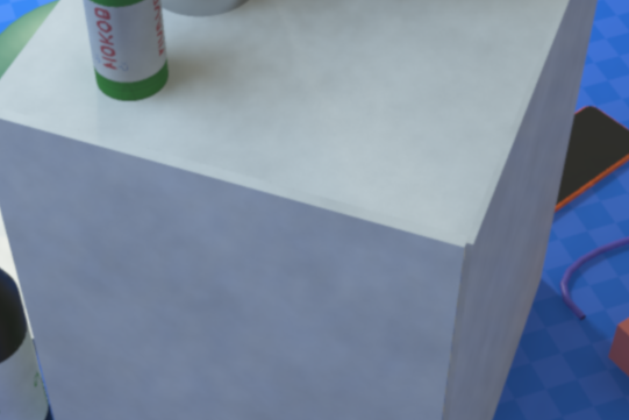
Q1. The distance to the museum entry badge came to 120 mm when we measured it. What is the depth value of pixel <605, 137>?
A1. Looks like 1385 mm.

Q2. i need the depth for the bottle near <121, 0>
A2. 713 mm, roughly.

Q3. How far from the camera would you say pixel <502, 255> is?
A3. Close to 862 mm.

